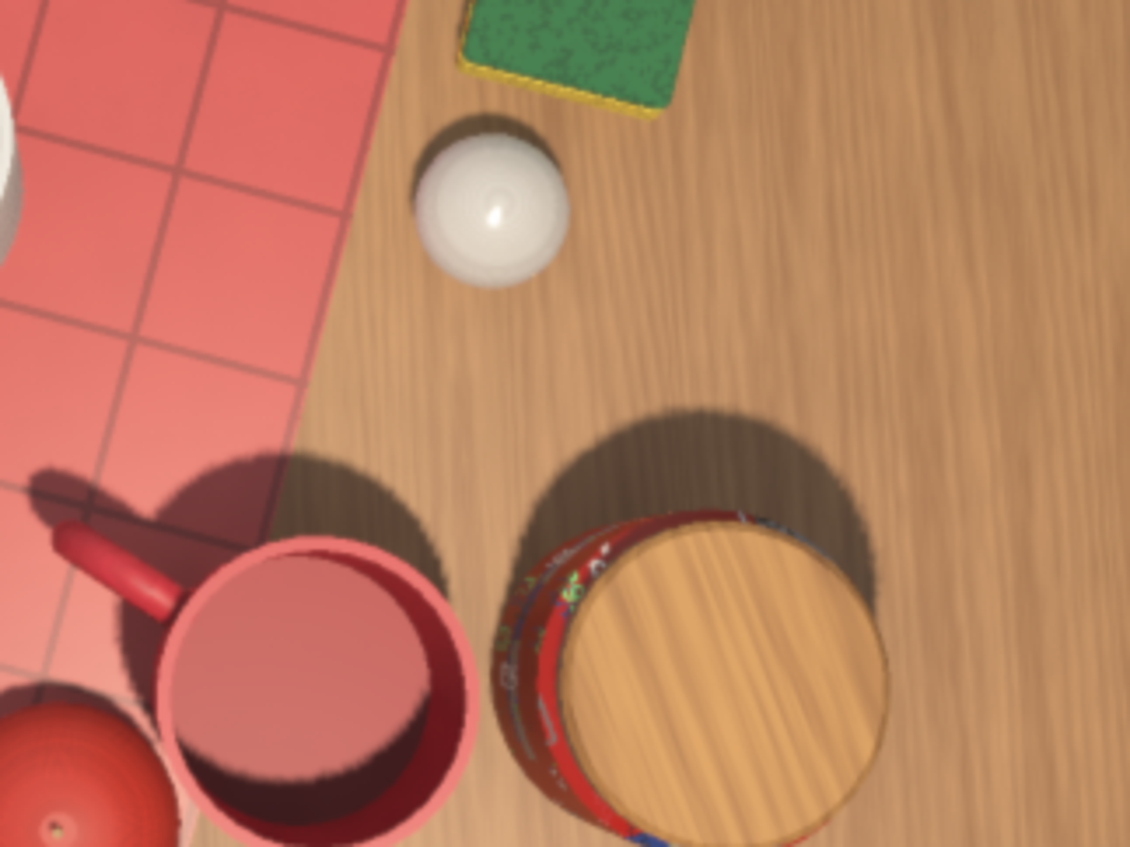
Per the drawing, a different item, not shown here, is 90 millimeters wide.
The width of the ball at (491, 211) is 38 millimeters.
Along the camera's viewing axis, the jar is 810 millimeters out.
